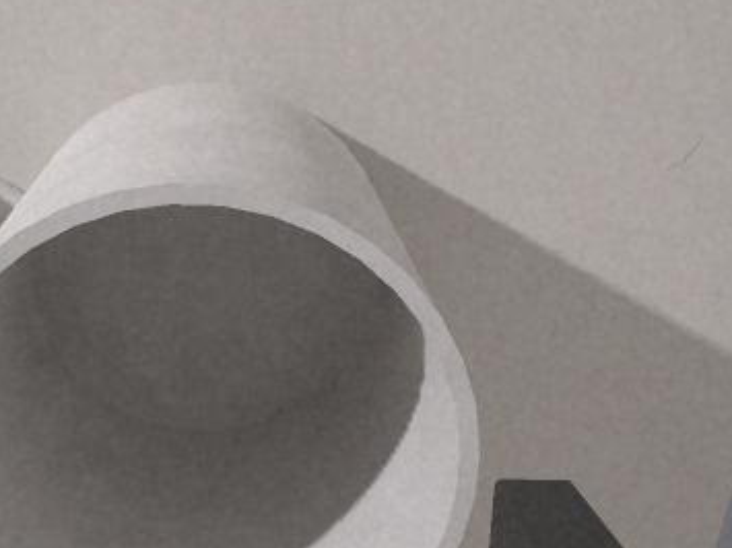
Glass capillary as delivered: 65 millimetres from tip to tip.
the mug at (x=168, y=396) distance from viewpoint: 277 millimetres
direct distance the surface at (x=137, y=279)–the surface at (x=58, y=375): 29 millimetres
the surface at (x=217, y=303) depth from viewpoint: 271 millimetres
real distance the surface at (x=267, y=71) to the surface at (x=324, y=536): 106 millimetres
